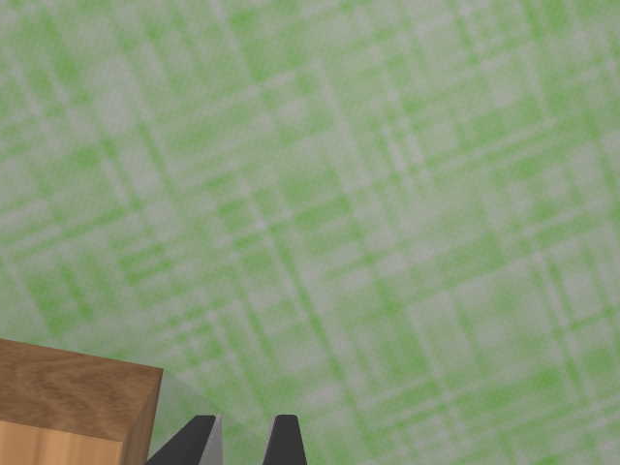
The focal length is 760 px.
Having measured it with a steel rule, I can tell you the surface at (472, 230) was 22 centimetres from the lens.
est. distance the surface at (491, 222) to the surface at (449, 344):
4 centimetres
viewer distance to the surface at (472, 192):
22 centimetres
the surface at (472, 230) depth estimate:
22 centimetres
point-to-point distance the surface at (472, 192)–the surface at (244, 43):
8 centimetres
